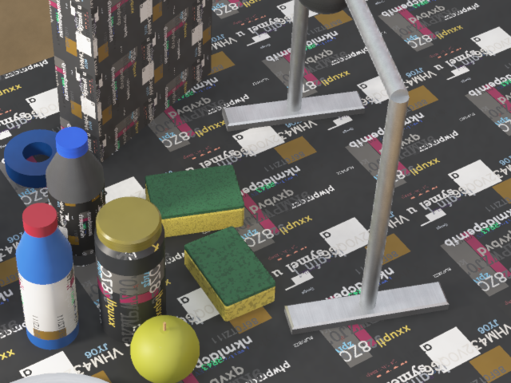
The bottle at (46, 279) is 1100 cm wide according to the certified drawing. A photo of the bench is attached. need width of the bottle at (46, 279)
It looks closer to 4.9 cm, so I'd double-check that 1100 cm.
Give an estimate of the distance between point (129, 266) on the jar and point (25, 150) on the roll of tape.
30.5 cm
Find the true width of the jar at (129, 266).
6.2 cm
